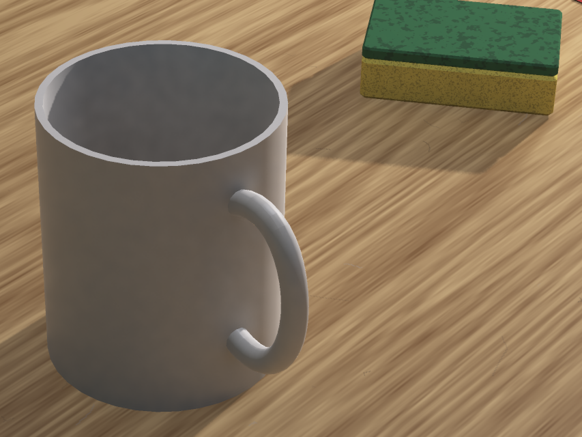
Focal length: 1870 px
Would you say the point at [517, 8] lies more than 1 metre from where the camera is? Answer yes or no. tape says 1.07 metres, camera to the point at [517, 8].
Yes.
